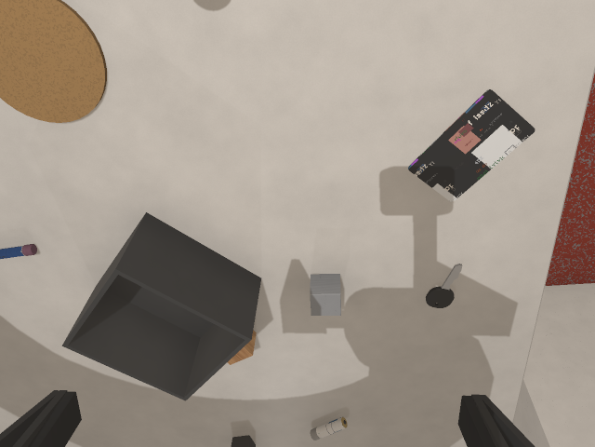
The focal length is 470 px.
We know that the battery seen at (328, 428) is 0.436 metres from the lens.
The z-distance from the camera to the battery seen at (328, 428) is 0.436 metres.
